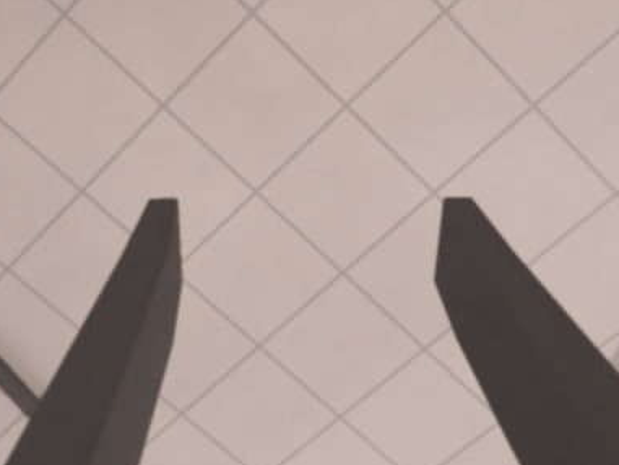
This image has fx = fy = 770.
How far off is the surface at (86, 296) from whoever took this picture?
Somewhere near 23.4 centimetres.
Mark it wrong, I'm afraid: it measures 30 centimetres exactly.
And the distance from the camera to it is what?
No need to estimate: it's 30 centimetres.
